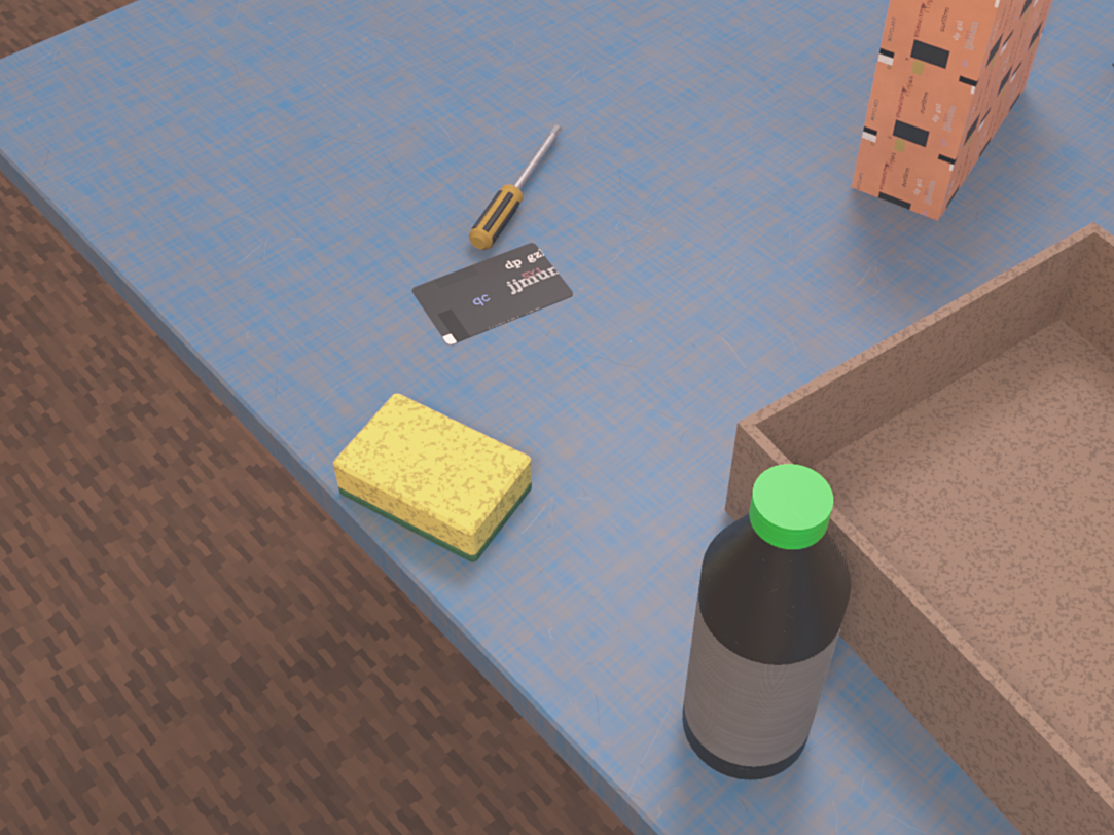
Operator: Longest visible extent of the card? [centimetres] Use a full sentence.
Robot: The span of the card along its longest direction is 8.5 cm.
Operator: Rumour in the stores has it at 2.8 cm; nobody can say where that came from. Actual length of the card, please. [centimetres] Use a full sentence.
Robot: The true length of the card, not its pixel size, is 8.5 cm.
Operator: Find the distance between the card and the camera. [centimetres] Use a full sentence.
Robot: Along the camera's viewing axis, the card is 81.8 cm out.
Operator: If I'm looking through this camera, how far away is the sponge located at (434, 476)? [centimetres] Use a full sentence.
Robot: In camera coordinates, the sponge located at (434, 476) has a depth of 69.2 cm.
